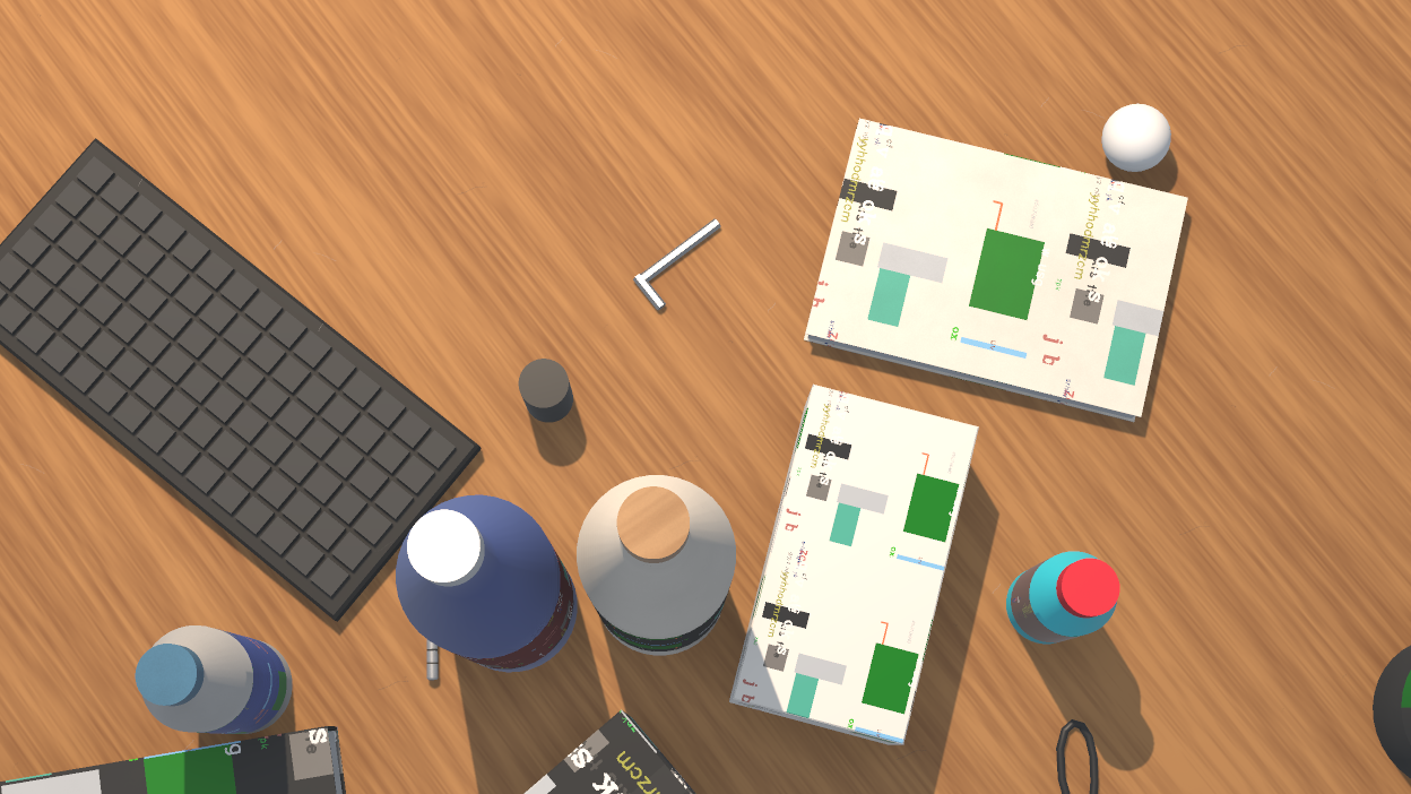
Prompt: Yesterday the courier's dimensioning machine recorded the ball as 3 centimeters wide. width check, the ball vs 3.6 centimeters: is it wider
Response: no

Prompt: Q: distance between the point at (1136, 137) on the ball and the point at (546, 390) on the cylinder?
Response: I get 29.1 centimeters.

